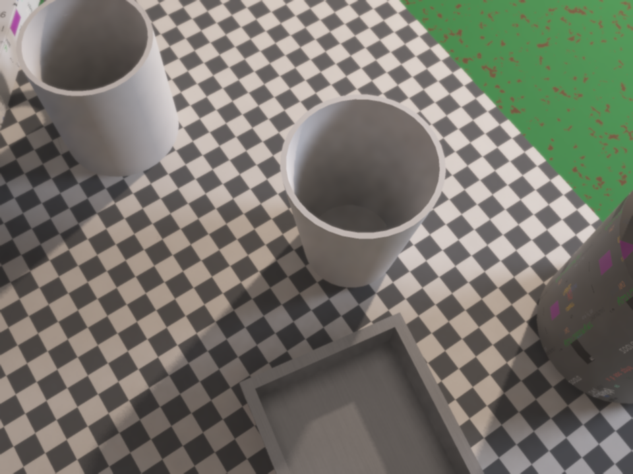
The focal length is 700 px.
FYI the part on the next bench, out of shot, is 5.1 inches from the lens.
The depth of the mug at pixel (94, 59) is 18.1 inches.
